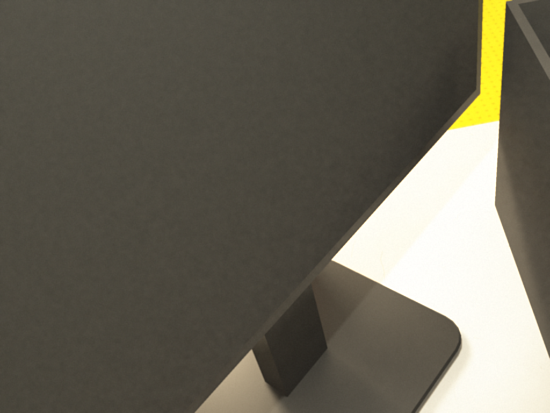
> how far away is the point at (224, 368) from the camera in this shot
Roughly 0.415 m
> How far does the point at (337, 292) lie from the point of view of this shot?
Roughly 0.584 m
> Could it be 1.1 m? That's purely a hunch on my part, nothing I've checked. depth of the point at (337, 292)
Roughly 0.584 m
